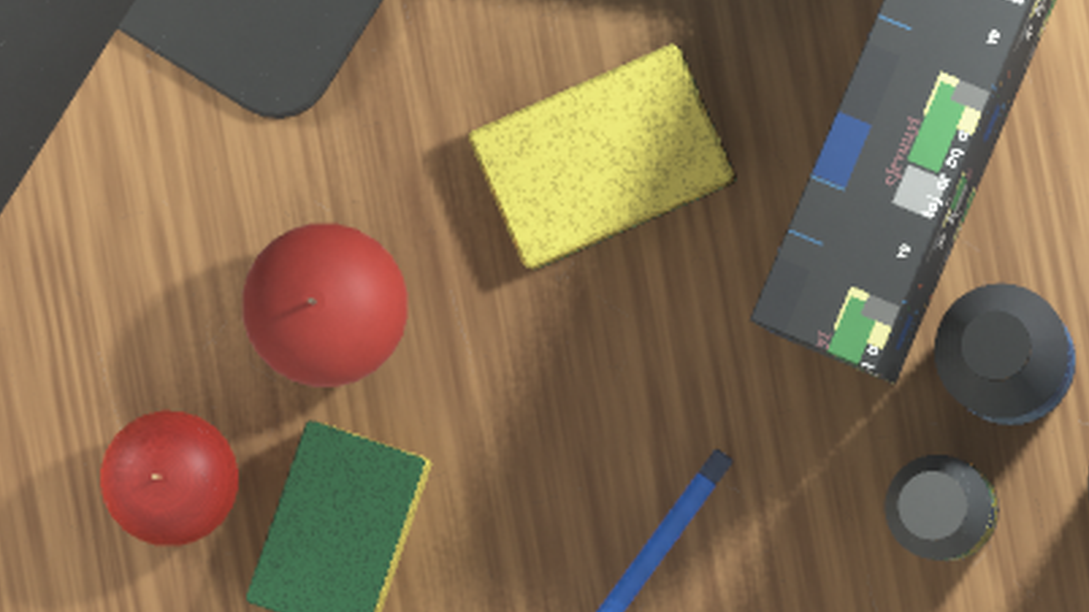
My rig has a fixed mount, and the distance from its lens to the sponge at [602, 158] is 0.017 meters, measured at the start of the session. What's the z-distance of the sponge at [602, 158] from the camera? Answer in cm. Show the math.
0.017 meters can't be right, so I'll go by the picture.
True size ≈ 10.5 cm
Opposite edges: (496, 203), (707, 111)
Apparent size = √((707 − 496)² + (203 − 111)²) = 230 px
Focal length ≈ 6260 px
Depth = focal length × true size / apparent size = 6260 × 10.5 / 230 = 285.8 cm
